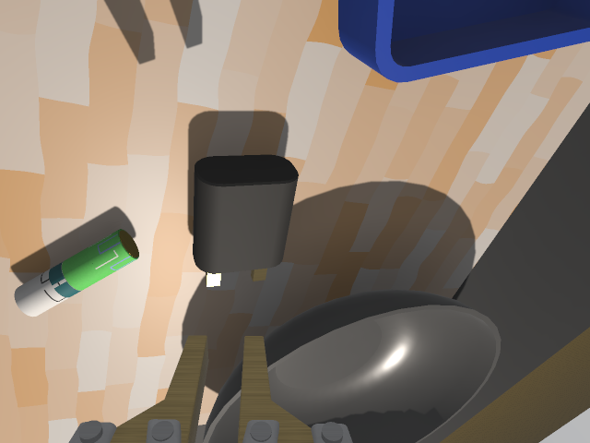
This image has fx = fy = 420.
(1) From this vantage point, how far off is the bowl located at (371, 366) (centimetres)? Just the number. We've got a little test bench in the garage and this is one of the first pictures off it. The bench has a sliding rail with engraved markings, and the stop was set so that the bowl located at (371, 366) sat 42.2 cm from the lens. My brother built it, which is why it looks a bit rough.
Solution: 42.2
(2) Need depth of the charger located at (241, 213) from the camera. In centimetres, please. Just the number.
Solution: 22.1
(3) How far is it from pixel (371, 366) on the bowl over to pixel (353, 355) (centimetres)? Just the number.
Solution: 3.6
